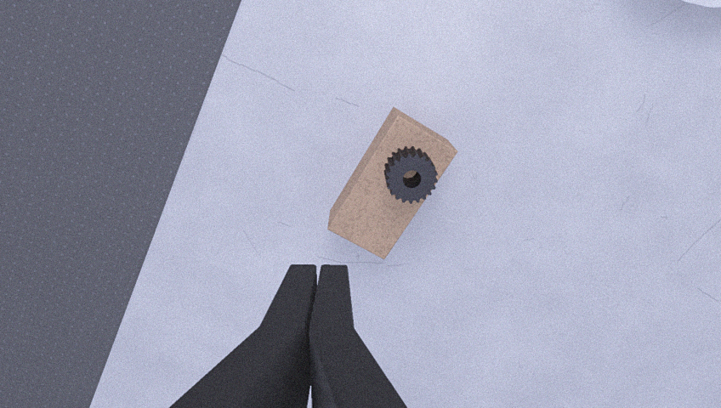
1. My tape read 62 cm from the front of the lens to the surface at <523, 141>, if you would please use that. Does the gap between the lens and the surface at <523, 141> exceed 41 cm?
yes
